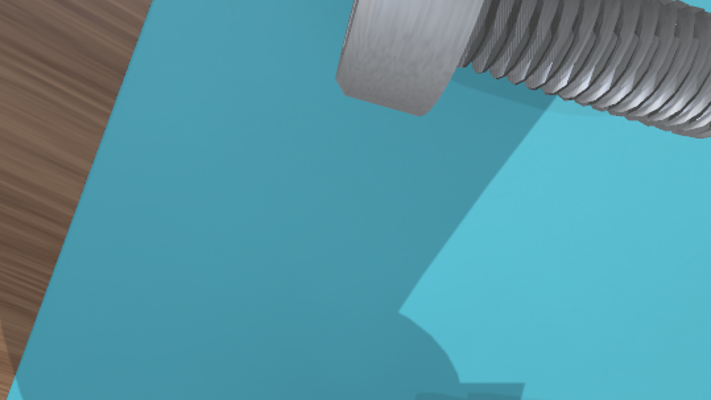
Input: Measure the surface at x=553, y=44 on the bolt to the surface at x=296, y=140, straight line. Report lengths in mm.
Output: about 47 mm
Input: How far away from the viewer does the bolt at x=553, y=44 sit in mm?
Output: about 60 mm
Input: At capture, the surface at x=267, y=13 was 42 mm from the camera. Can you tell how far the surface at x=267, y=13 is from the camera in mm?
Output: 42 mm
